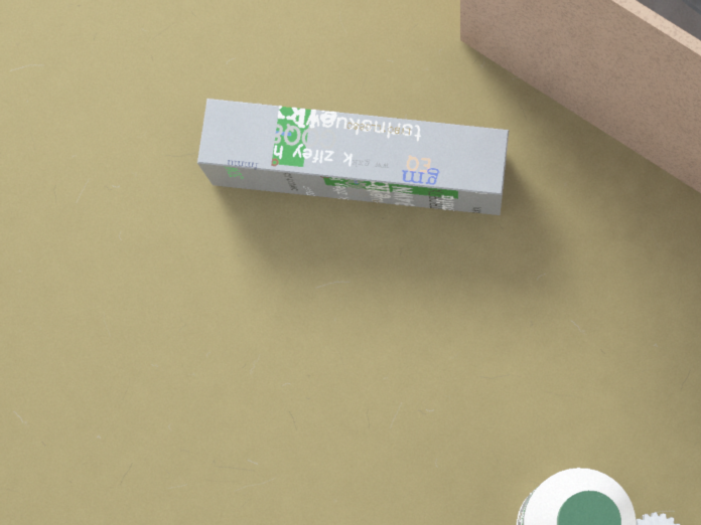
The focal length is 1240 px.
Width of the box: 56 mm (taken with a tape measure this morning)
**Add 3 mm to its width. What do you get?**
59 mm

